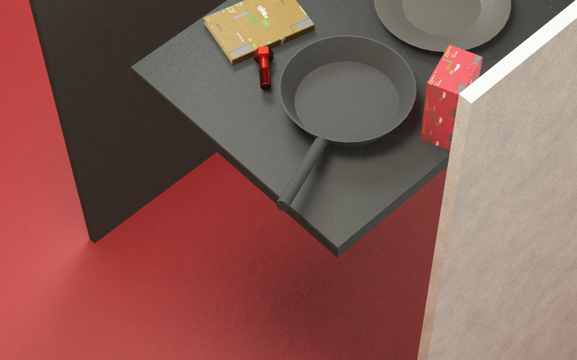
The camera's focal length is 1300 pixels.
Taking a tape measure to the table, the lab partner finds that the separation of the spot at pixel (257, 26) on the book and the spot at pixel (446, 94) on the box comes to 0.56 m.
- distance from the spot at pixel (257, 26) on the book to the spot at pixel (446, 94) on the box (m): 0.56
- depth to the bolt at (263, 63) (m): 3.02
